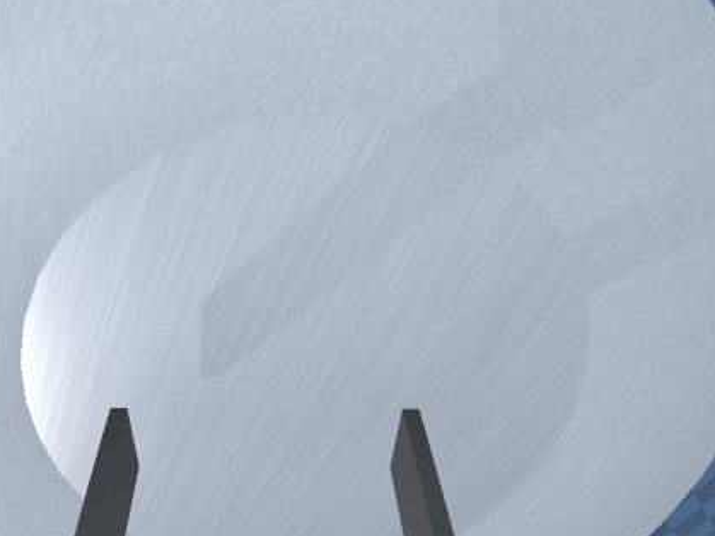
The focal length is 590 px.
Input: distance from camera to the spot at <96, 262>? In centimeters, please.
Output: About 9.8 centimeters
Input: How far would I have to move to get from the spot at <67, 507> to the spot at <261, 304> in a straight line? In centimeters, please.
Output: About 7.6 centimeters
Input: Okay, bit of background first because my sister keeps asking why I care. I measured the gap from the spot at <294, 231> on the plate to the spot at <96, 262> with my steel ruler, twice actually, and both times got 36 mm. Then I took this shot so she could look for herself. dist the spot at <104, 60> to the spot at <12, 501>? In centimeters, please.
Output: About 10.5 centimeters
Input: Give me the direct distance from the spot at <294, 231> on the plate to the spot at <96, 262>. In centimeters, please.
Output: 3.6 centimeters
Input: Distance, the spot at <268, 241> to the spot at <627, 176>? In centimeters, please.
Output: About 6.6 centimeters
